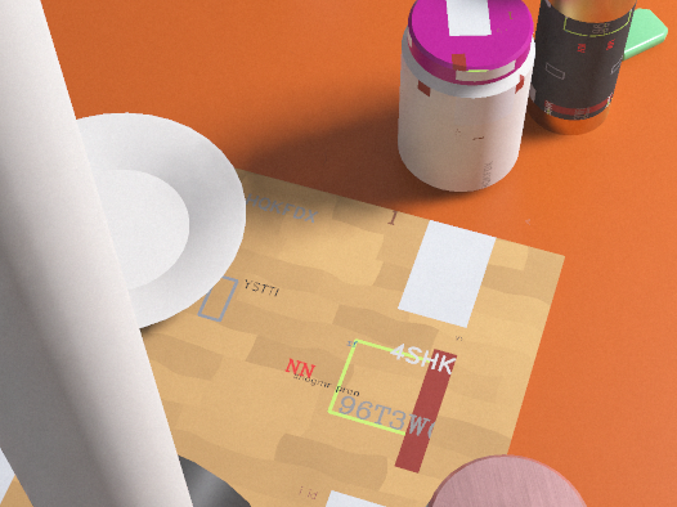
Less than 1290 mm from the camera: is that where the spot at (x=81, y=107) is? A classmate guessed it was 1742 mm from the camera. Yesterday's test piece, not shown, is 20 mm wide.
yep

